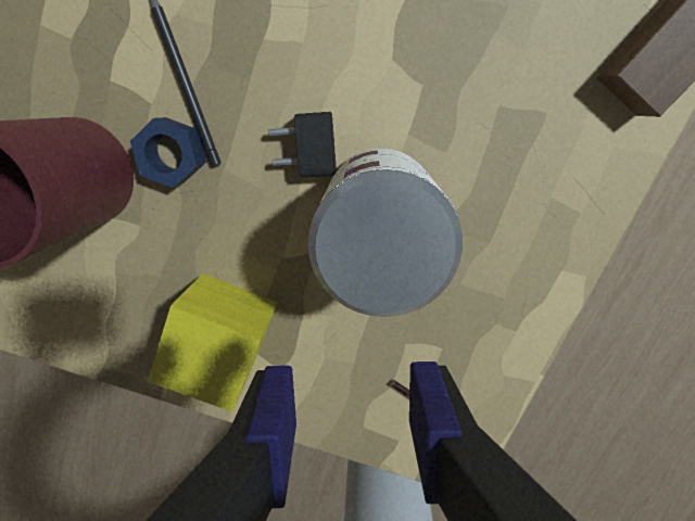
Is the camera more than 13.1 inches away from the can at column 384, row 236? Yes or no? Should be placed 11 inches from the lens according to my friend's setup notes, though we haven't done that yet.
no
